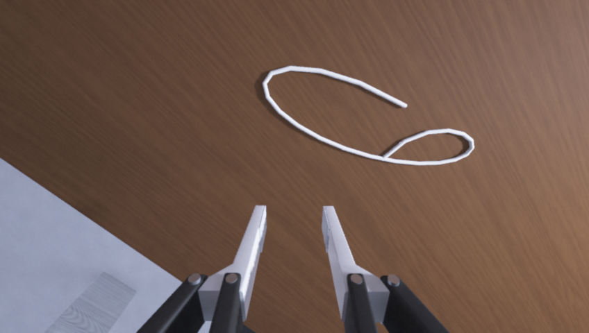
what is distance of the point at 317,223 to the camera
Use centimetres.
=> 24.8
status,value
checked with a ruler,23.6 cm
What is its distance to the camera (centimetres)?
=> 23.6
